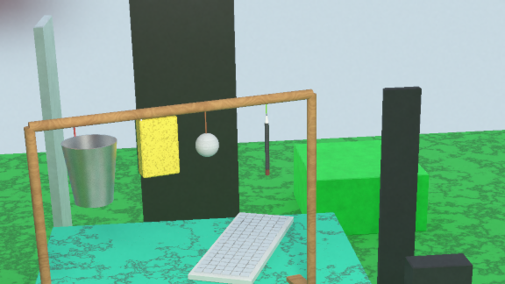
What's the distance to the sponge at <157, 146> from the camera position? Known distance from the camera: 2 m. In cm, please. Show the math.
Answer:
Depth ≈ 200.0 cm, as given
So the depth is 200.0 cm.
